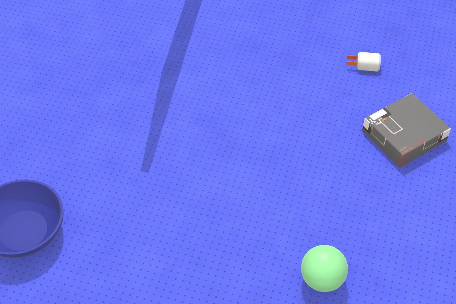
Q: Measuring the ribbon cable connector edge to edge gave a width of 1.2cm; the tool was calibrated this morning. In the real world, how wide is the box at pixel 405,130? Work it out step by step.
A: Depth ≈ 103.8 cm
Endpoints: (377, 145), (434, 113)
Size in pixels = √((434 - 377)² + (145 - 113)²) = 65 px
Focal length ≈ 780 px
Real size = depth × size in pixels / focal length = 103.8 × 65 / 780 = 8.7 cm
